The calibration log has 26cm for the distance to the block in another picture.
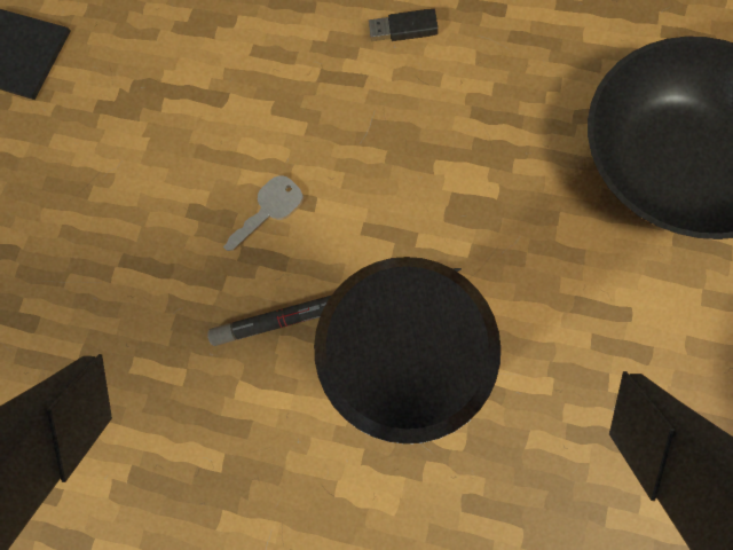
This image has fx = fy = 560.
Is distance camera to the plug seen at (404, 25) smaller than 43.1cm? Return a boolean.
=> true
